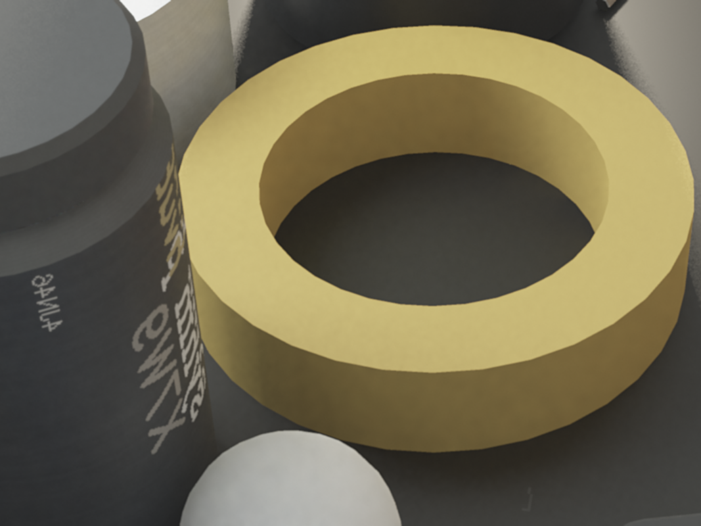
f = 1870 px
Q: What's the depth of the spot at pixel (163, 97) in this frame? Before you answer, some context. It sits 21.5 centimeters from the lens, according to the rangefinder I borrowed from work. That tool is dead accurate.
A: 21.5 centimeters
